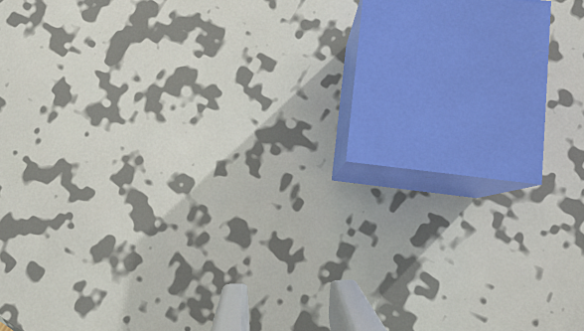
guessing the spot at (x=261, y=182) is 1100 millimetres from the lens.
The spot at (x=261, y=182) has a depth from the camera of 149 millimetres.
